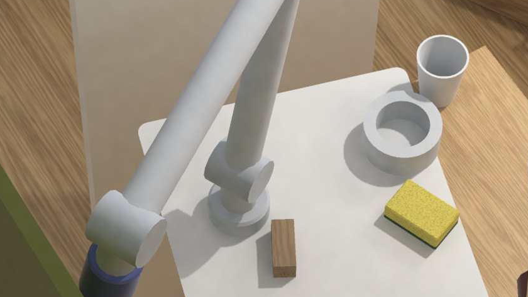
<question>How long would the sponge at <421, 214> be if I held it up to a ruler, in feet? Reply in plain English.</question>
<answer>I'd put the sponge at <421, 214> at 0.3 ft.</answer>
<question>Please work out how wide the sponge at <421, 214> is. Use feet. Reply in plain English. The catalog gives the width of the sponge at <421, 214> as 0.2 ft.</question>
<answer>The answer is 0.2 ft.</answer>
